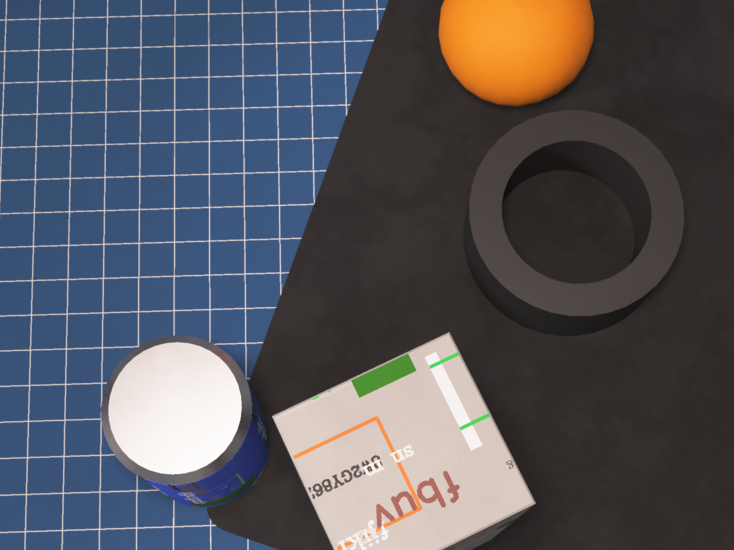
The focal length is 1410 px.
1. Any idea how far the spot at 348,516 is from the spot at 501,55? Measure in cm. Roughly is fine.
about 29 cm
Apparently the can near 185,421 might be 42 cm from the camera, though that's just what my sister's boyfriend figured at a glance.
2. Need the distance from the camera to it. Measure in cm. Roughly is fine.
about 62 cm
